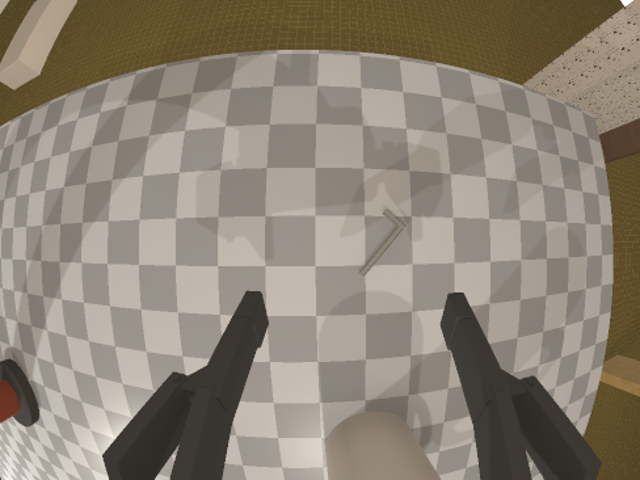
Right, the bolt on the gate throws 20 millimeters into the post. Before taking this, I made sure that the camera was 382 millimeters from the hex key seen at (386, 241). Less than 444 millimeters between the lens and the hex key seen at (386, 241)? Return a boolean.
True

